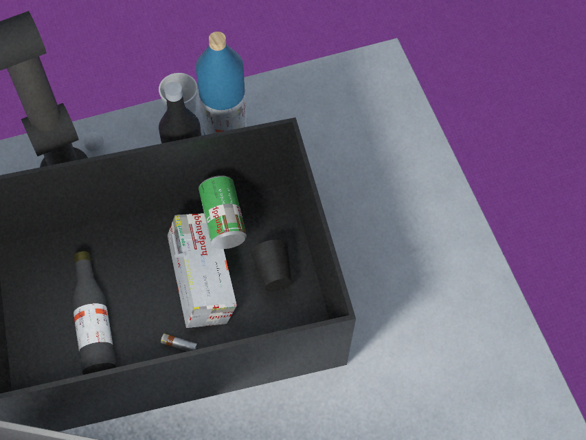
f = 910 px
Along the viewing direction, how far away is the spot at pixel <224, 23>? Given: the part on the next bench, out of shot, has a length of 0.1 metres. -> 3.13 metres
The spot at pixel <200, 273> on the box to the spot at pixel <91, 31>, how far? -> 1.72 metres
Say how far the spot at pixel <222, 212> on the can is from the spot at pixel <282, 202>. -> 0.2 metres
